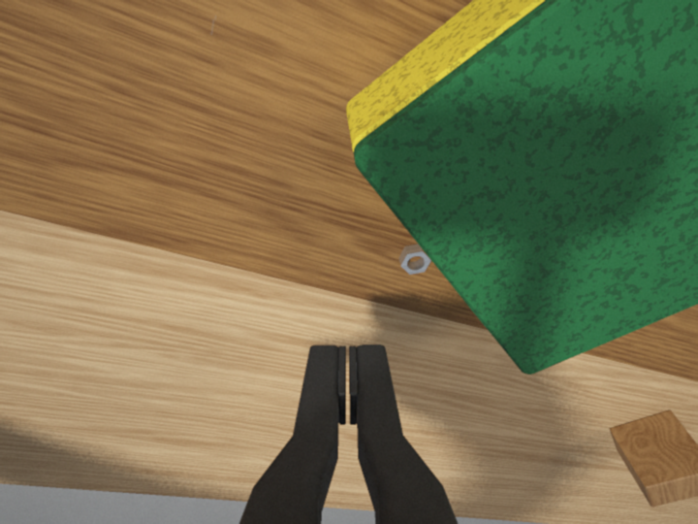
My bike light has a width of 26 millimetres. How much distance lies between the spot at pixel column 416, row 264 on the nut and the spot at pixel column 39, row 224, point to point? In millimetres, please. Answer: about 131 millimetres
